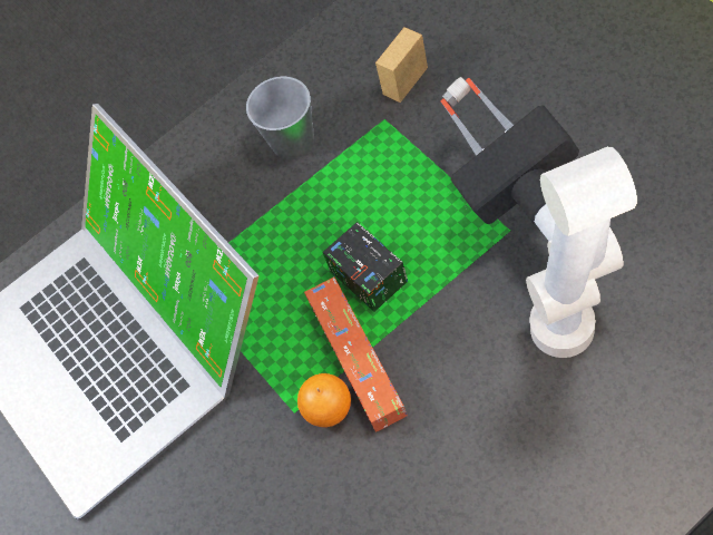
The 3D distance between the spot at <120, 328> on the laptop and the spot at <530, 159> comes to 22.9 in.
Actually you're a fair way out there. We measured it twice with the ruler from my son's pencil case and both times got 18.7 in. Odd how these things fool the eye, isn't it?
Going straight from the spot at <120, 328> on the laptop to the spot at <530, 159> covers 18.7 in.
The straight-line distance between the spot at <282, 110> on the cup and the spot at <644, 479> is 22.5 in.
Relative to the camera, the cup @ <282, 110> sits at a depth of 47.9 in.
